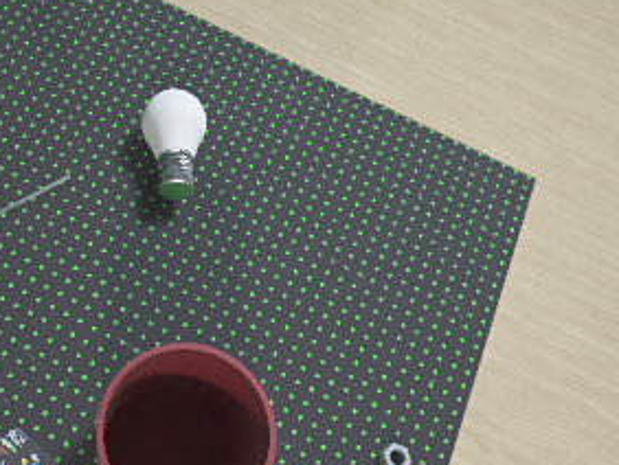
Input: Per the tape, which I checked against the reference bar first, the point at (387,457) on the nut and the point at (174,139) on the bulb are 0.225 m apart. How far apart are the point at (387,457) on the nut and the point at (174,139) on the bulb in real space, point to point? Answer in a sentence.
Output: I'll go with the given 0.225 m.
